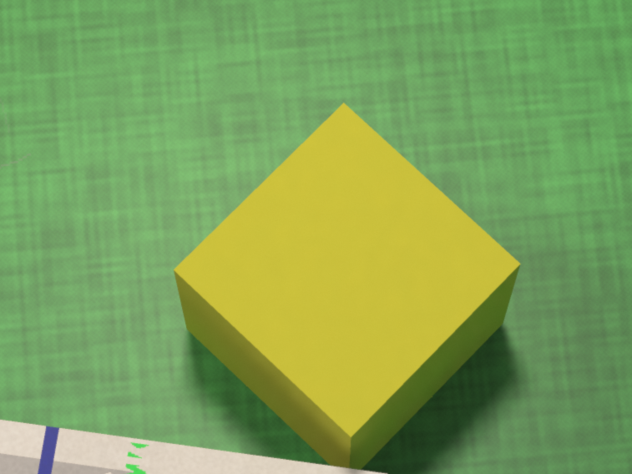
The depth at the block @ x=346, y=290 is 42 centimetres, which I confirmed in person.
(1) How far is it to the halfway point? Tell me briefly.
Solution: That would be 21 centimetres.
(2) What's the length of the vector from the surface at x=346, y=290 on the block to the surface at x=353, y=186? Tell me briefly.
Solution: Straight line: 1.9 centimetres.
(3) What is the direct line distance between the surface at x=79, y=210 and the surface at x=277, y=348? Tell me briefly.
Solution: 6.8 centimetres
